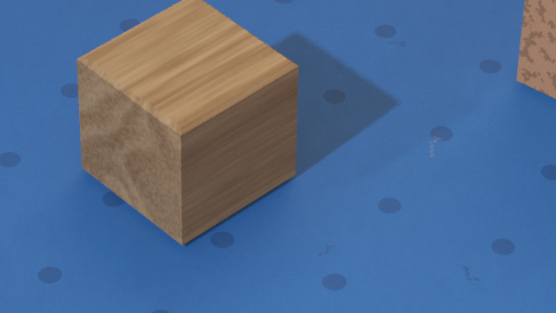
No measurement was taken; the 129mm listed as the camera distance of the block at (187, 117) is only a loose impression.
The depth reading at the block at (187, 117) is 404mm.
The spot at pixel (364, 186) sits 431mm from the camera.
